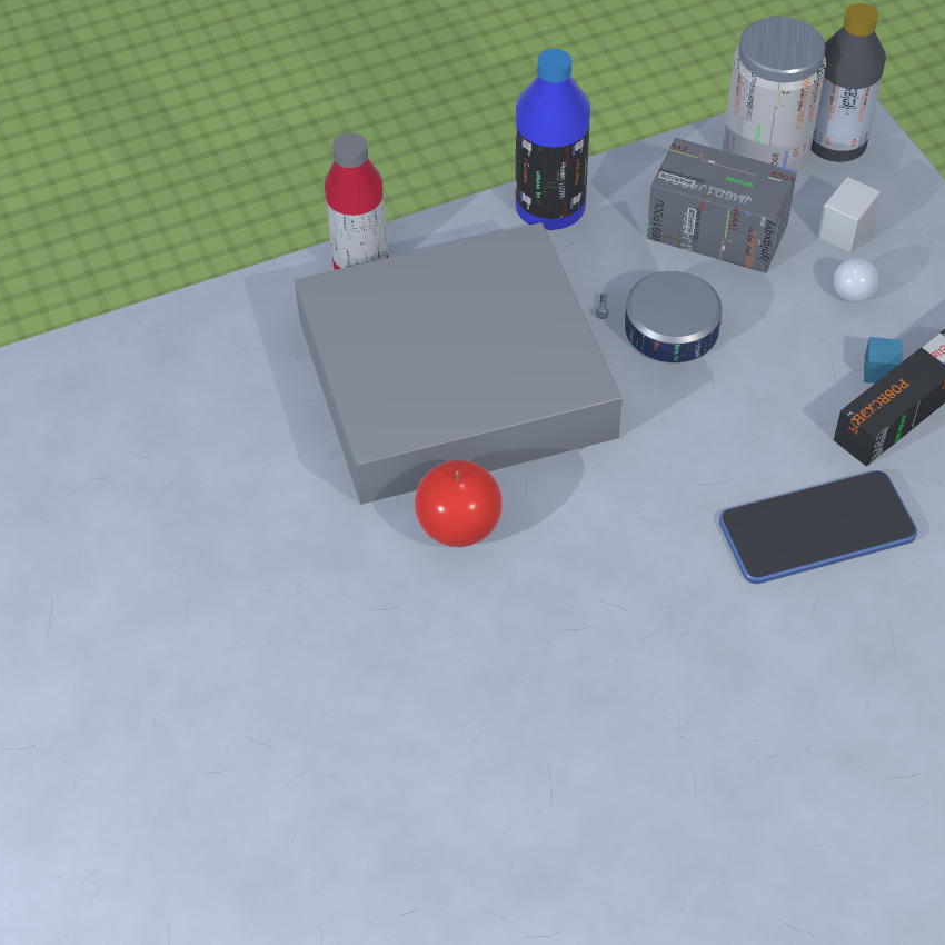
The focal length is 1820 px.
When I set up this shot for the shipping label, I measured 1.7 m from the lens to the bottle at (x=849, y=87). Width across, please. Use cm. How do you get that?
Depth = 170.0 cm (given)
Edges: (823, 79), (878, 86)
Size in pixels = sqrt((878 - 823)^2 + (86 - 79)^2) = 55 px
Real size = depth * size in pixels / focal length = 170.0 * 55 / 1820 = 5.1 cm
